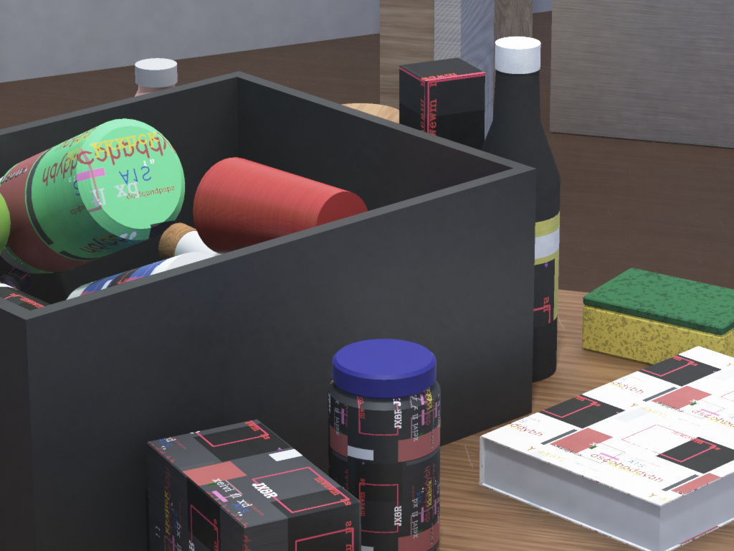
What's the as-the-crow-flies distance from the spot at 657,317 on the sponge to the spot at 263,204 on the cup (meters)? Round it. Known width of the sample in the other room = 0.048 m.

~0.3 m

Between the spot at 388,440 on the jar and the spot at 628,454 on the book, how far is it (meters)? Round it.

About 0.2 m, straight-line.

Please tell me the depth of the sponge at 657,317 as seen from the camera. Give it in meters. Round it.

Maybe 2 m.

